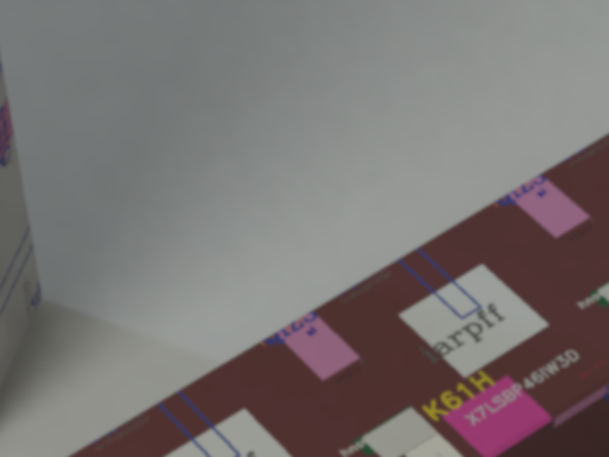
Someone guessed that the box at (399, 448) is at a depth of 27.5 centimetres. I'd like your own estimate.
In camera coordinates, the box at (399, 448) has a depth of 46.4 centimetres.
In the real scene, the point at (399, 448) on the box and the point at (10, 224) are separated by 9.6 centimetres, point to point.
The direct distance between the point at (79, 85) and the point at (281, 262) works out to 6.8 centimetres.
